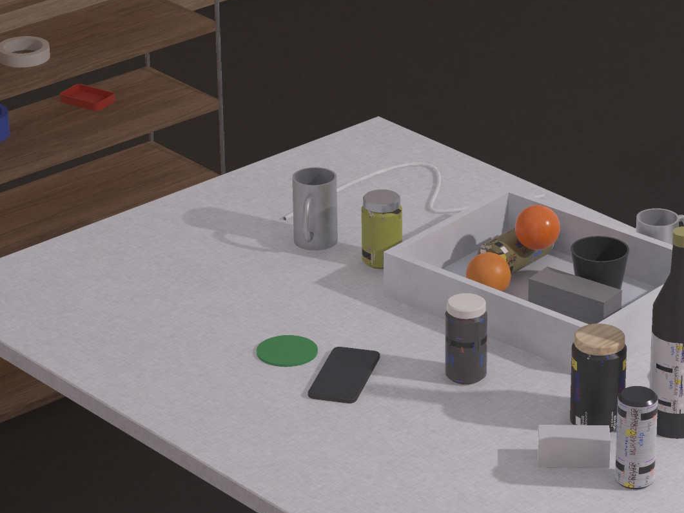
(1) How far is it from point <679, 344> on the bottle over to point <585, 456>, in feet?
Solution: 0.7
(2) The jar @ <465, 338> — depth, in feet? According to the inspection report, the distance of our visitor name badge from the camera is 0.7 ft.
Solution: 12.9
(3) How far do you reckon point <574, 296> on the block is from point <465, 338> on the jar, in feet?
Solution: 0.8
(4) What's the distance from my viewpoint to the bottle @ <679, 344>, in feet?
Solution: 12.3
